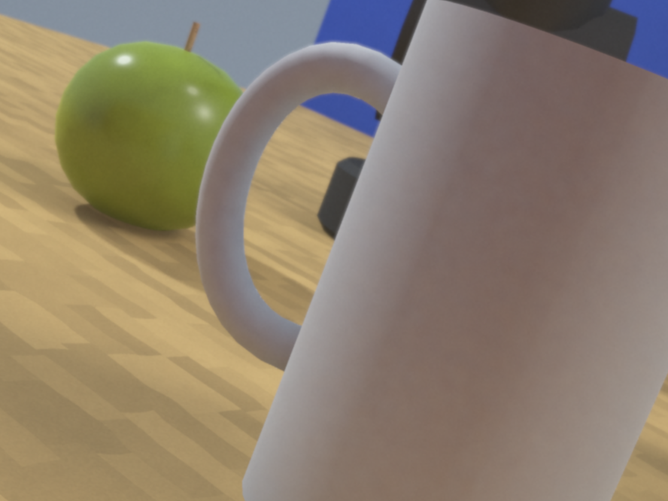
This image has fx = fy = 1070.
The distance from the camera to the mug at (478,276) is 0.17 m.
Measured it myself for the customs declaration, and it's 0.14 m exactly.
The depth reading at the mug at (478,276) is 0.14 m.
